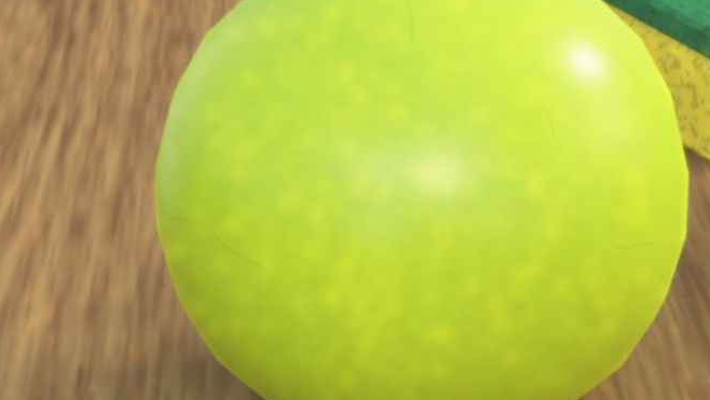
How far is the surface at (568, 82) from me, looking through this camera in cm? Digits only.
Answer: 35.5
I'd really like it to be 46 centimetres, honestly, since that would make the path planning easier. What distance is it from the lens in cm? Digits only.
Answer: 35.5
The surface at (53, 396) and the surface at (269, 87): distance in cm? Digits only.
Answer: 7.4
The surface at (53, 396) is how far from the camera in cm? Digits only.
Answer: 40.3
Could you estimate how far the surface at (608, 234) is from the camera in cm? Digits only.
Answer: 35.5
